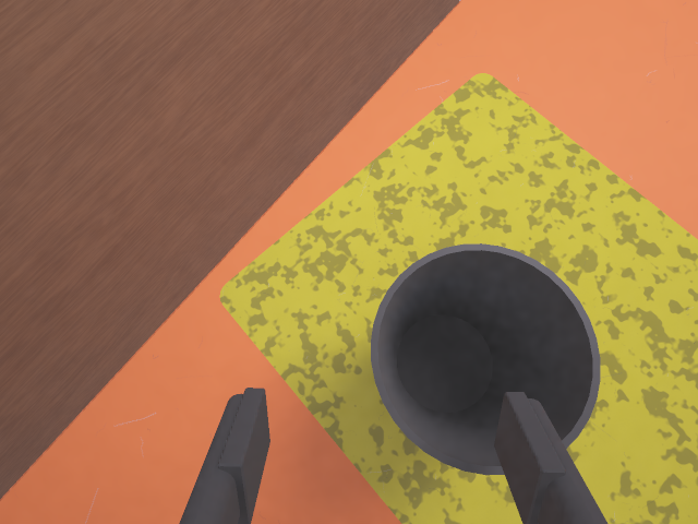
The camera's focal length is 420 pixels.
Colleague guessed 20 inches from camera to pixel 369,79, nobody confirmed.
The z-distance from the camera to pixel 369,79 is 44 inches.
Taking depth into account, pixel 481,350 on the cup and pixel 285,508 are 6 inches apart.
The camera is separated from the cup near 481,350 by 10 inches.
